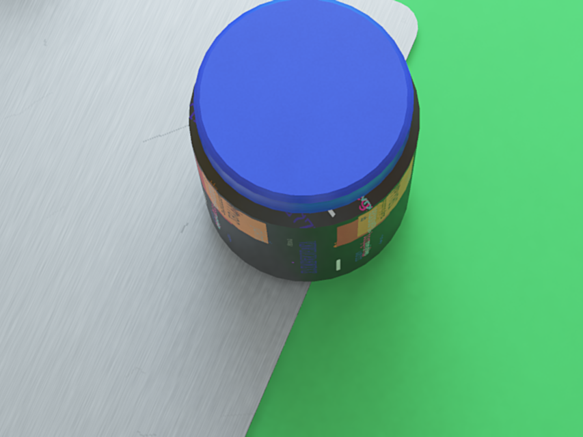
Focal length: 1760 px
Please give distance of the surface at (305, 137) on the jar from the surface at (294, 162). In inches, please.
0.3 in.
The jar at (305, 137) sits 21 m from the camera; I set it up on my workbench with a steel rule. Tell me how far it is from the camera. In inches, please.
It looks closer to 21.3 in, so I'd double-check that 21 m.
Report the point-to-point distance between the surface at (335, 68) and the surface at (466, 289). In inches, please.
4.8 in.
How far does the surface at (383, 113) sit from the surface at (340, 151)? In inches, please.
0.7 in.
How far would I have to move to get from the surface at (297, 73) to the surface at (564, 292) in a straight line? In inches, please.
5.7 in.
